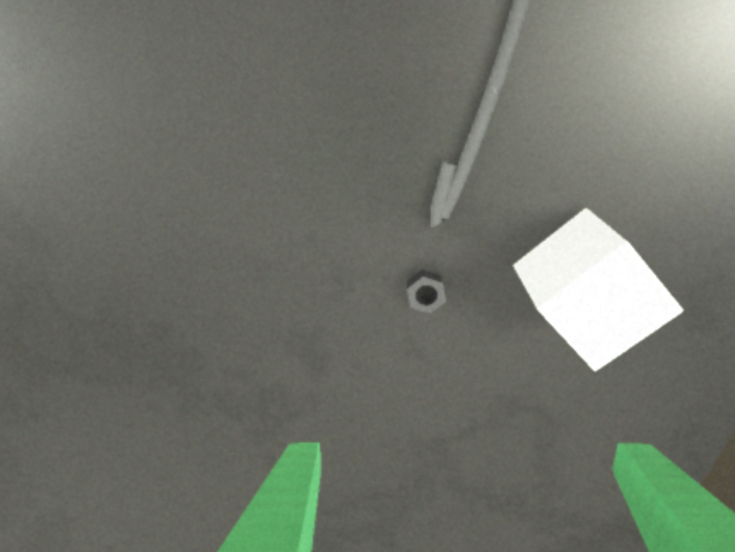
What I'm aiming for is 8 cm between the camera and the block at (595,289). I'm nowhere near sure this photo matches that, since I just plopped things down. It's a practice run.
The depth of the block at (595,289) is 19 cm.
